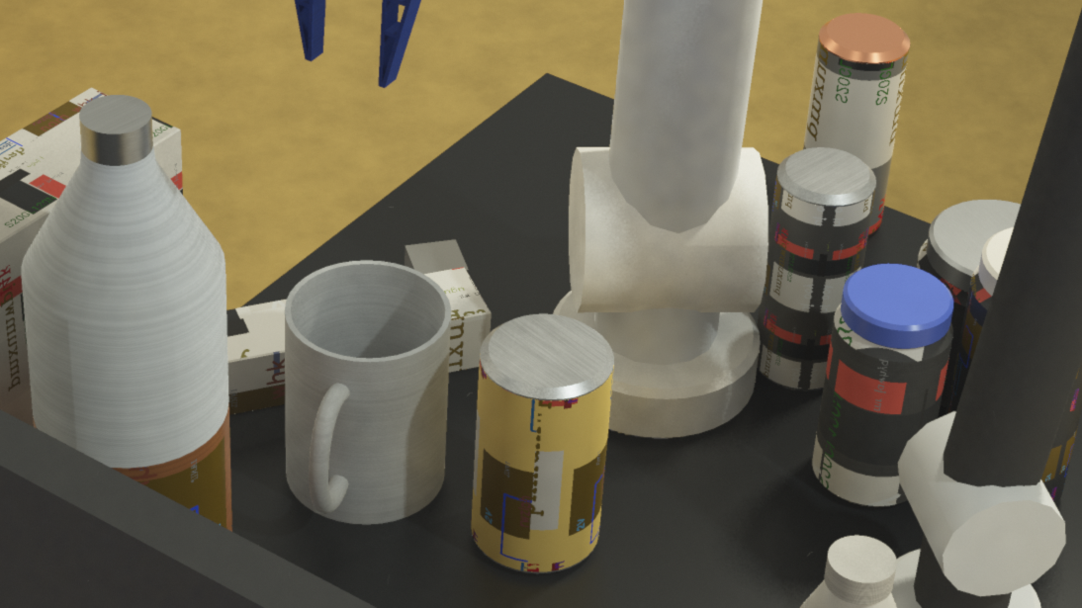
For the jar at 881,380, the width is 6 centimetres.
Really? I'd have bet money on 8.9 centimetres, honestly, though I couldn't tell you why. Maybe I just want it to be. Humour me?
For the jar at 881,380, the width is 6 centimetres.
